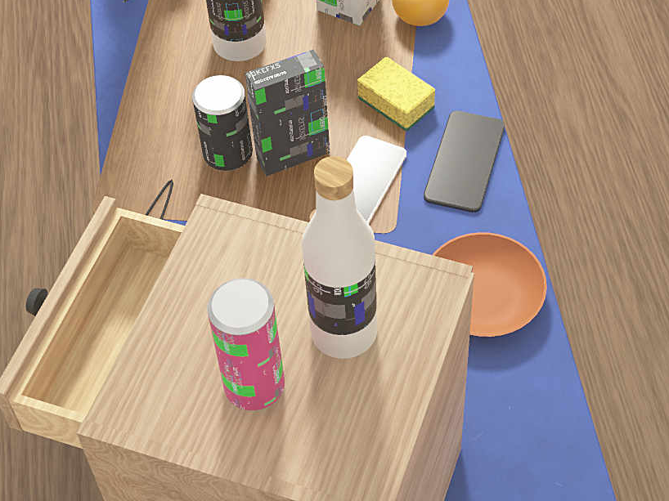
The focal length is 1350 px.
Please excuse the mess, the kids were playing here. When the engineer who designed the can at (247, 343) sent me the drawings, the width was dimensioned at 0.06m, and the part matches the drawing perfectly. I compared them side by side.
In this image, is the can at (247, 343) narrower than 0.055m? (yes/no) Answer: No.
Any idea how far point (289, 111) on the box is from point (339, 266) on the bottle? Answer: Roughly 0.749m.
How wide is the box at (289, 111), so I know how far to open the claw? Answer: Roughly 0.117m.
